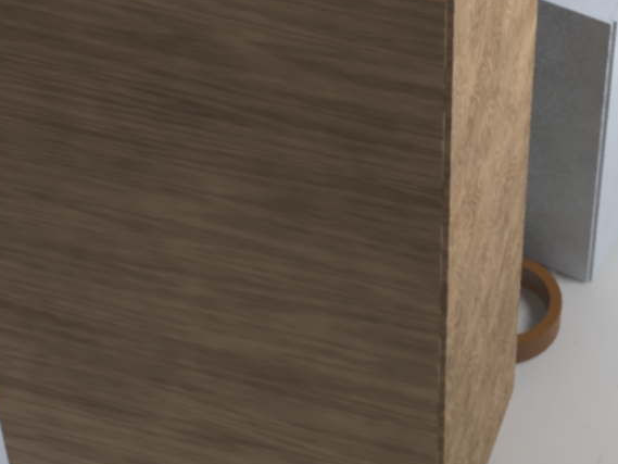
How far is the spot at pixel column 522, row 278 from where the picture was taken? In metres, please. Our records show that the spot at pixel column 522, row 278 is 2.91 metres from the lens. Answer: 2.91 metres
